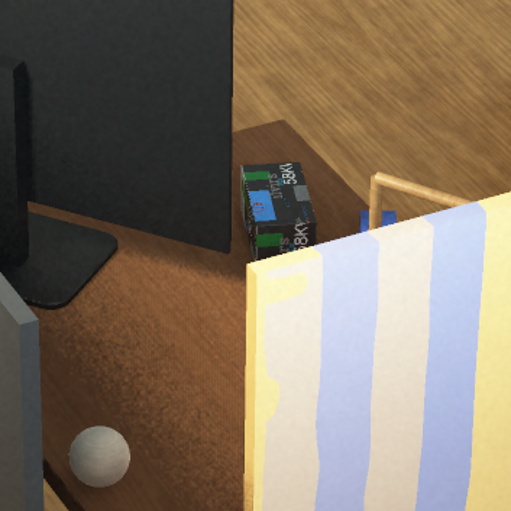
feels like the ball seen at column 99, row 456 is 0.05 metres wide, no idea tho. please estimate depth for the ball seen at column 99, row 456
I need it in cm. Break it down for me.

Physical size ~ 6.4 cm
Endpoints: (70, 456), (129, 456)
Size in pixels = 129 - 70 = 59 px
Focal length ~ 3560 px
Distance from the camera = focal length * physical size / size in pixels = 3560 * 6.4 / 59 = 386.2 cm
